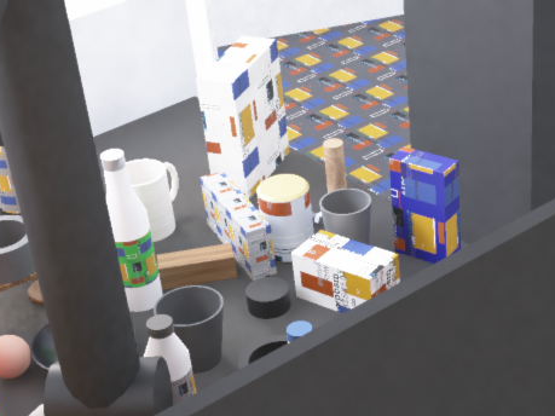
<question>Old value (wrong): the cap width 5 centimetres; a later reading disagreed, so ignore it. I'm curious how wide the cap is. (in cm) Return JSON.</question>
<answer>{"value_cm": 6}</answer>
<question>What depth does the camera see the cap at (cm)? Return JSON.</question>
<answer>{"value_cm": 169}</answer>
